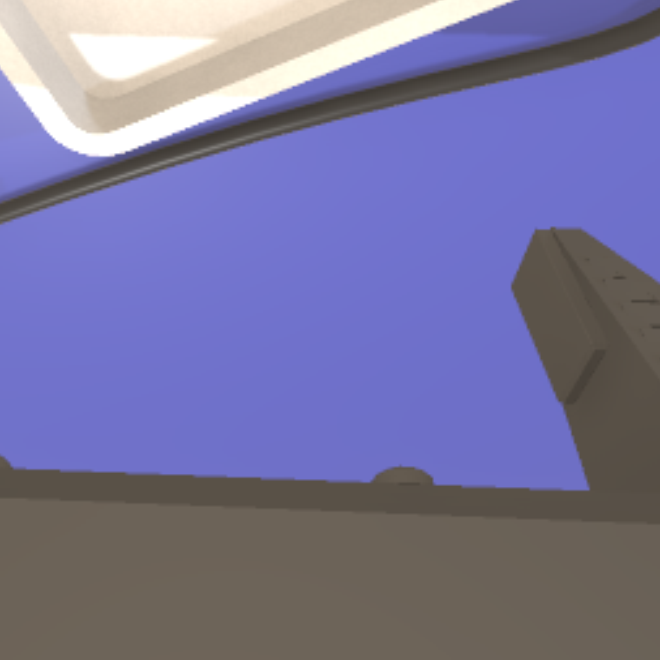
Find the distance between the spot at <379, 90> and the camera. 14.4 centimeters
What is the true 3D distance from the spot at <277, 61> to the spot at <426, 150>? 4.8 centimeters
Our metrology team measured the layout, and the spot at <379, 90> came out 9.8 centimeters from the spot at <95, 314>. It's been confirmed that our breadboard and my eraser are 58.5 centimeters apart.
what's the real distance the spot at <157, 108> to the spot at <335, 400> 12.3 centimeters
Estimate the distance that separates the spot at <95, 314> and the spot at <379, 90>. 9.8 centimeters
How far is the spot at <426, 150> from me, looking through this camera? 16.2 centimeters
